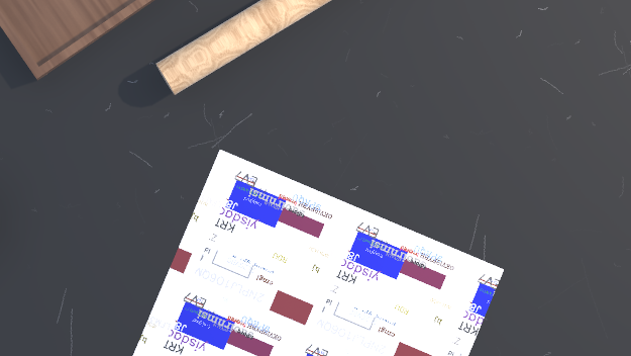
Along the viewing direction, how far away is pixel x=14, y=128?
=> Approximately 6 feet.
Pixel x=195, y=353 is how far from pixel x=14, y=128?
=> Approximately 0.6 feet.
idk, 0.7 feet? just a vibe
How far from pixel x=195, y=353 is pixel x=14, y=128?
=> Approximately 0.6 feet.
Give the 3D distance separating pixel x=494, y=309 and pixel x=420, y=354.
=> Approximately 0.2 feet.
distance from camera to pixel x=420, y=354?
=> Approximately 6 feet.
